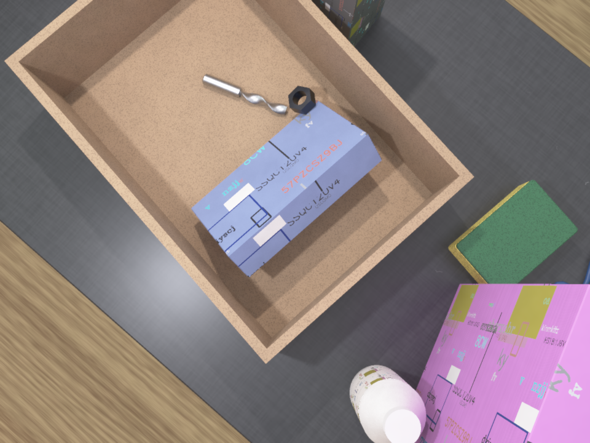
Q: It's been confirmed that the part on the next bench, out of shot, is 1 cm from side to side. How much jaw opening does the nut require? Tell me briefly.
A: Width-wise, the nut comes in at 2.9 cm.
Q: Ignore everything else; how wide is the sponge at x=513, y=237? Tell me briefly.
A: The sponge at x=513, y=237 measures 7.5 cm across.
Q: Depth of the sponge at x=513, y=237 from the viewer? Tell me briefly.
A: In camera coordinates, the sponge at x=513, y=237 has a depth of 65.4 cm.
